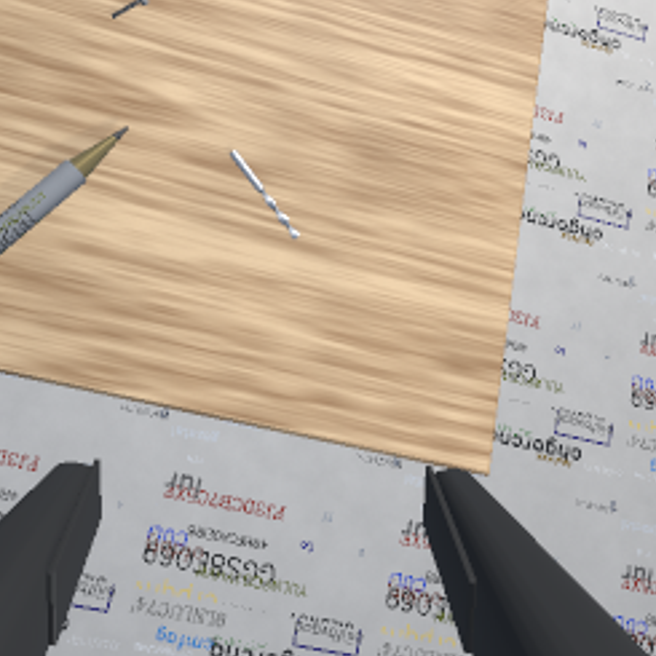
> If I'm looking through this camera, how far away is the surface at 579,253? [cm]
147.7 cm
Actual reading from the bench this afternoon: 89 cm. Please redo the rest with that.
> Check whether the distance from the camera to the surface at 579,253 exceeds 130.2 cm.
no
